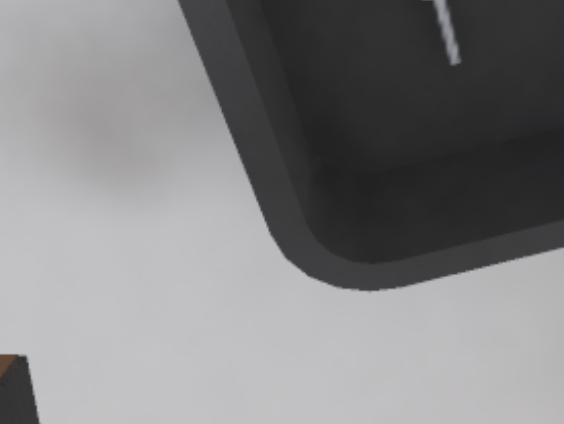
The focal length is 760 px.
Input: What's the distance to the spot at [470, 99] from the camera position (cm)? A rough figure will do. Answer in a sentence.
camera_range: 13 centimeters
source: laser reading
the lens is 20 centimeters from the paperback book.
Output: That's 13 centimeters.
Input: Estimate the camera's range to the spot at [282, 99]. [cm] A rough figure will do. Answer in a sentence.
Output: That's 12 centimeters.
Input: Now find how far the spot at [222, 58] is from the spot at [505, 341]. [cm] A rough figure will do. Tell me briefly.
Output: Straight line: 10 centimeters.
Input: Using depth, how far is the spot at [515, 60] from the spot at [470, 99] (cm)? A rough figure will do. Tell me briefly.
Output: 1 centimeter
